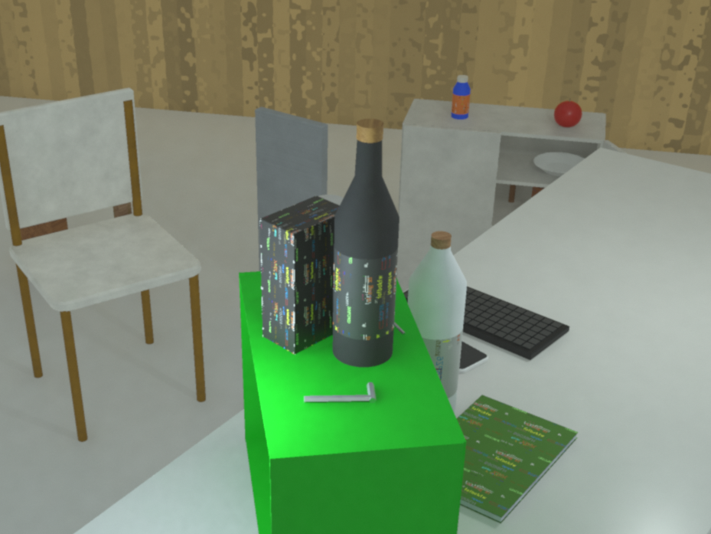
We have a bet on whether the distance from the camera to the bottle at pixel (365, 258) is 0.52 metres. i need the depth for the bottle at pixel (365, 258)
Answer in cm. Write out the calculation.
Physical size ≈ 7.3 cm
Opposite edges: (335, 242), (397, 243)
Size in the image = √((397 − 335)² + (243 − 242)²) = 62 px
Focal length ≈ 1070 px
Depth = focal length × physical size / size in the image = 1070 × 7.3 / 62 = 126.0 cm
